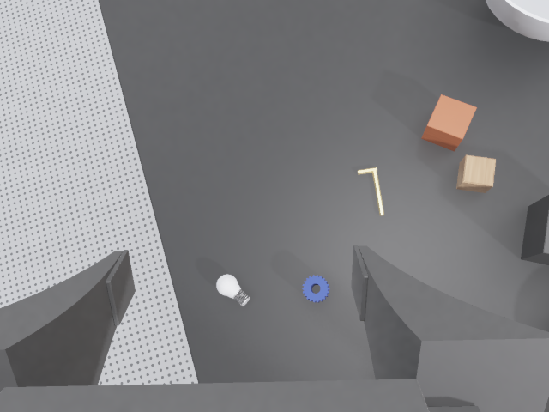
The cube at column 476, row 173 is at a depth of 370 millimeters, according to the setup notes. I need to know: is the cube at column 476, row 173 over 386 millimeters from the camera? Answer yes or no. No.
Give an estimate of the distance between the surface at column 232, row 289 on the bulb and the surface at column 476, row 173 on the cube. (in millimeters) Approximately 222 millimeters.
